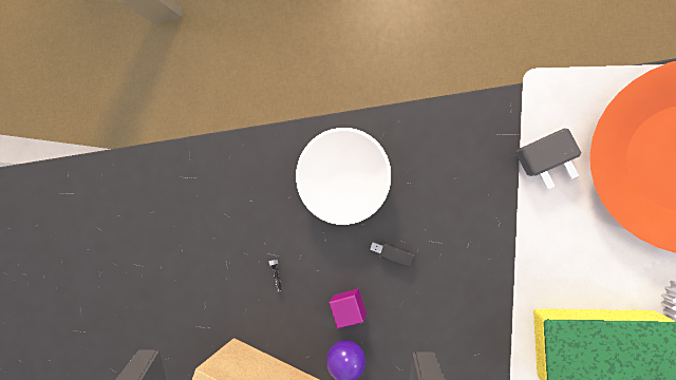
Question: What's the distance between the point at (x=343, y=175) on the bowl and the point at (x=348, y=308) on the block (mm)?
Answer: The 3D distance between the point at (x=343, y=175) on the bowl and the point at (x=348, y=308) on the block comes to 138 mm.

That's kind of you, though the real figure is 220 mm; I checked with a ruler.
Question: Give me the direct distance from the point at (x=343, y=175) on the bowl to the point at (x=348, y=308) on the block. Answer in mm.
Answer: From the point at (x=343, y=175) on the bowl to the point at (x=348, y=308) on the block it is 220 mm.

